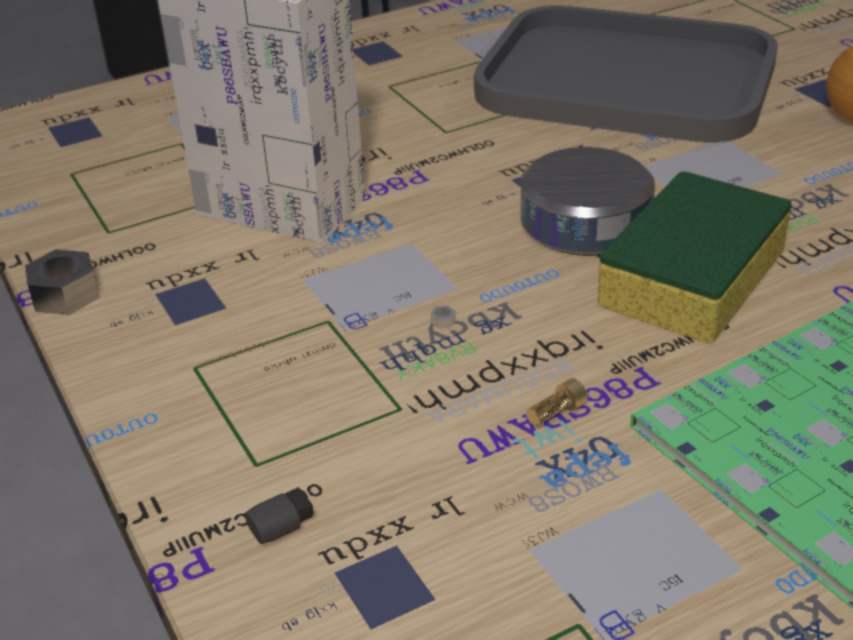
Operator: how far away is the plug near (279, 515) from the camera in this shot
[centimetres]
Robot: 55.5
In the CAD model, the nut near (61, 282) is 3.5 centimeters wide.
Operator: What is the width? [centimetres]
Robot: 3.5
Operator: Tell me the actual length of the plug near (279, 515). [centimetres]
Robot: 2.8
